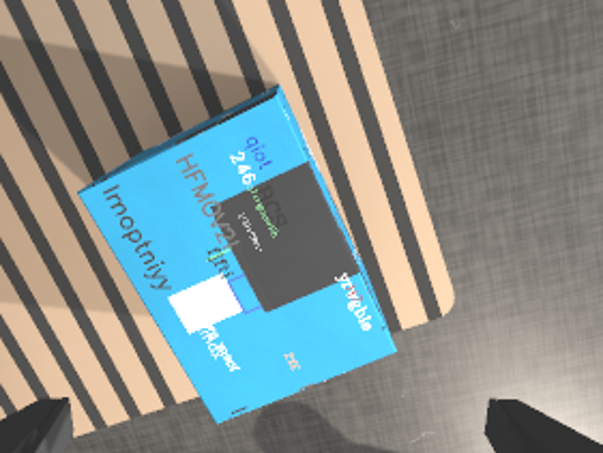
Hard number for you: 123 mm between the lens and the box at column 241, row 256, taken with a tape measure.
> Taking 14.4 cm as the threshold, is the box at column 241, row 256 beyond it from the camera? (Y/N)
N
